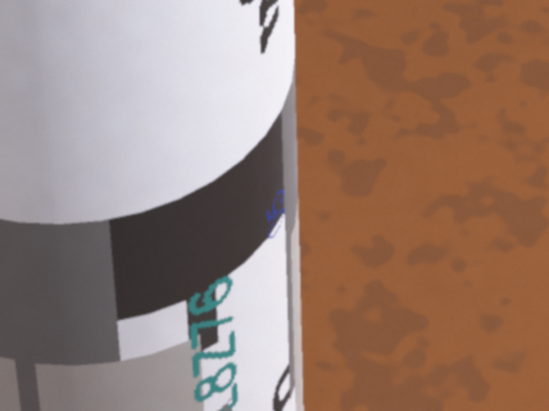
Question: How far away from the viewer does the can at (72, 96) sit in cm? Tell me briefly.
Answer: The depth at the can at (72, 96) is 35.5 cm.

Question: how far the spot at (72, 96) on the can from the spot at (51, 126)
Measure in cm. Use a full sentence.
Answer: As the crow flies, the spot at (72, 96) on the can to the spot at (51, 126) is 0.5 cm.

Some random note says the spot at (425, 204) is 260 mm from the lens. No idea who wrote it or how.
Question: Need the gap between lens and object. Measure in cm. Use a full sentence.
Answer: Along the camera's viewing axis, the spot at (425, 204) is 48.5 cm out.

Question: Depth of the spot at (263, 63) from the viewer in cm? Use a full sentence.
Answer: The range from the camera to the spot at (263, 63) is 37 cm.

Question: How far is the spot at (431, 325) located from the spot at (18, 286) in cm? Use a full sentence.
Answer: The direct distance between the spot at (431, 325) and the spot at (18, 286) works out to 10.5 cm.

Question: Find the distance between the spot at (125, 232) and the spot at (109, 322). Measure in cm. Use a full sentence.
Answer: As the crow flies, the spot at (125, 232) to the spot at (109, 322) is 1.5 cm.

